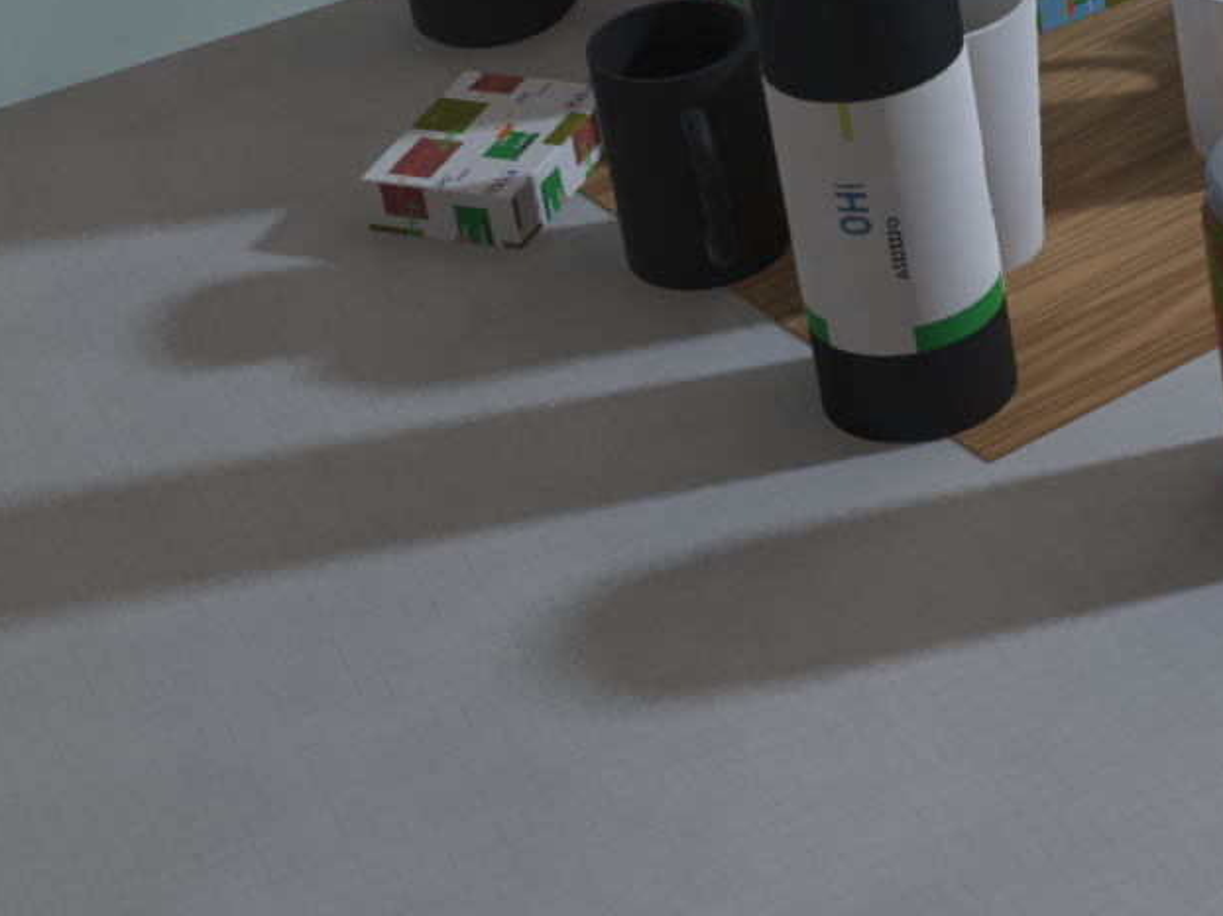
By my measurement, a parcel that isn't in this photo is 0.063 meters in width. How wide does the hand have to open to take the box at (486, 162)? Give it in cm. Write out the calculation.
Depth ≈ 212.1 cm
Opposite edges: (389, 148), (593, 171)
Span in the image = sqrt((593 - 389)^2 + (171 - 148)^2) = 205 px
Focal length ≈ 5020 px
True span = depth * span in the image / focal length = 212.1 * 205 / 5020 = 8.7 cm
